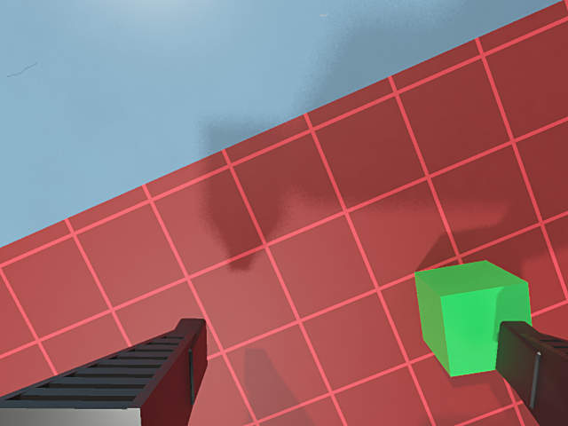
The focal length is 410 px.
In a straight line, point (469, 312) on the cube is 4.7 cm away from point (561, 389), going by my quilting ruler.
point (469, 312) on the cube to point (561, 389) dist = 4.7 cm
